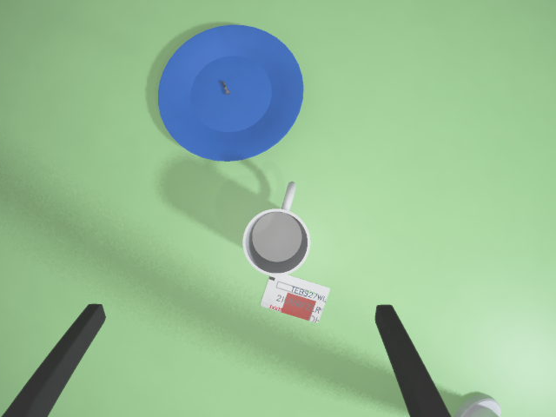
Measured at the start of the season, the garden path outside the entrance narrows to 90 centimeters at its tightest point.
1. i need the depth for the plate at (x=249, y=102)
approximately 49.6 centimeters
